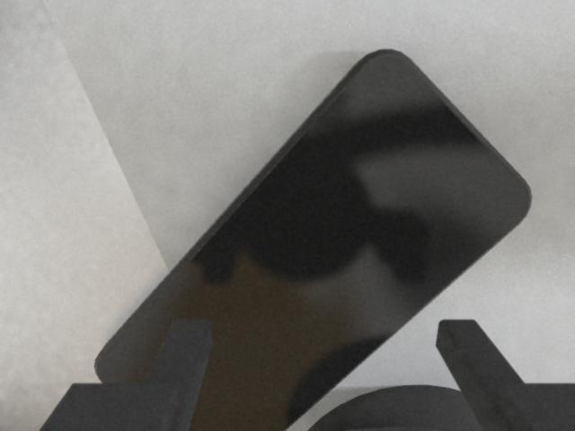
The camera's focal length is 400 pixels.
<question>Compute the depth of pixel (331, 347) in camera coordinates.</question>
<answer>130 mm</answer>
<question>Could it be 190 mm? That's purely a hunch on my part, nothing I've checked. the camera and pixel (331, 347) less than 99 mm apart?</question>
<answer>no</answer>
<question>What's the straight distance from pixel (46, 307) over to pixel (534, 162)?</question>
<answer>165 mm</answer>
